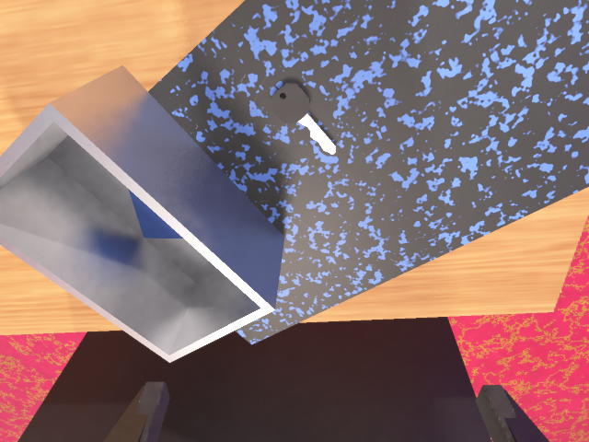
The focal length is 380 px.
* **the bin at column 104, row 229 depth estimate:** 28.1 centimeters.
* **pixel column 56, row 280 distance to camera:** 23.6 centimeters.
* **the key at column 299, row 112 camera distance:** 24.2 centimeters.
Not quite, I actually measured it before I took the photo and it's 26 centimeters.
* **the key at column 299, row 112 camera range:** 26 centimeters.
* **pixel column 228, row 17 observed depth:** 23.3 centimeters.
